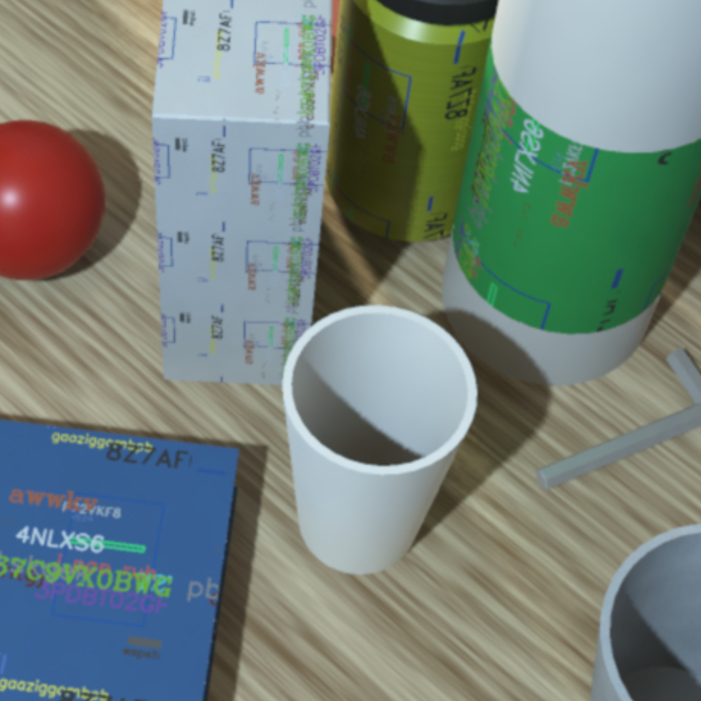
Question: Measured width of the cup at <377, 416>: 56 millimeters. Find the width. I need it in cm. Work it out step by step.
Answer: Actual span = 5.6 cm (as stated)
So the width is 5.6 cm.
